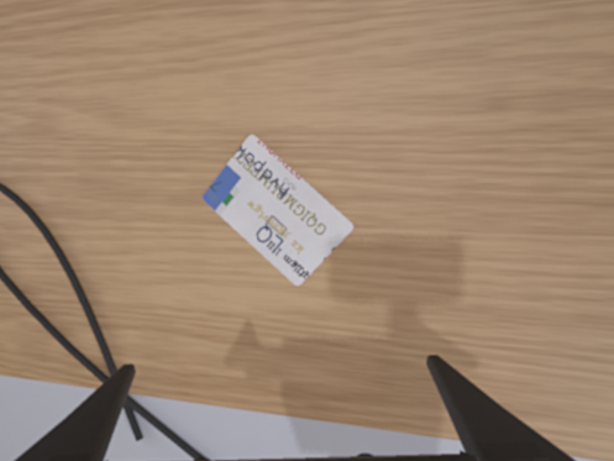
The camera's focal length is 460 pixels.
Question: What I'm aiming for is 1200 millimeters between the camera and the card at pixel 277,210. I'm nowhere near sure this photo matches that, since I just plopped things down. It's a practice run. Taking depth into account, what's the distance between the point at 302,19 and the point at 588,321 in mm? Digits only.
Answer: 234

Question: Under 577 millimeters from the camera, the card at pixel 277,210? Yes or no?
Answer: yes

